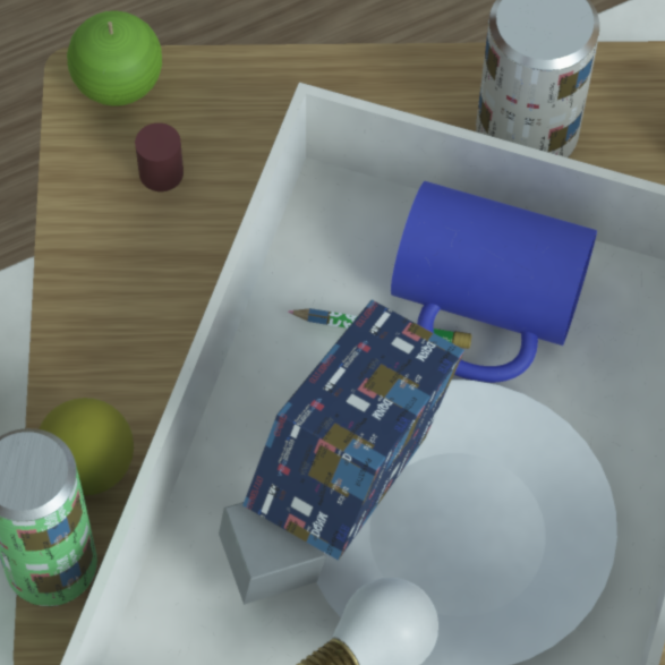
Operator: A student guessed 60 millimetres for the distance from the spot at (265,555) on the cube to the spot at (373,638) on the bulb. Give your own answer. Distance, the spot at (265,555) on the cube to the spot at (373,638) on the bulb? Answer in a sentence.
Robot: It comes to 75 millimetres.
